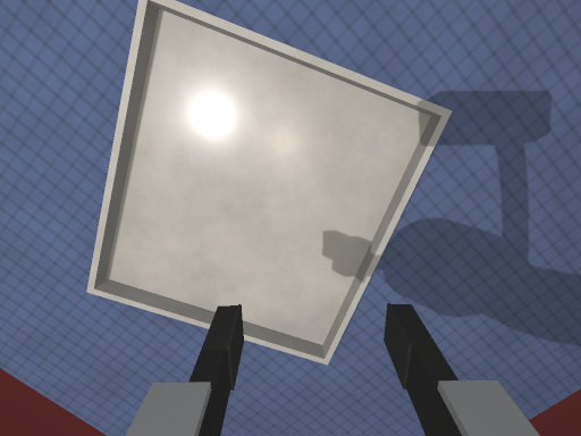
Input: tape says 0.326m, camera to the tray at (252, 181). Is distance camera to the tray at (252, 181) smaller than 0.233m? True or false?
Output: False
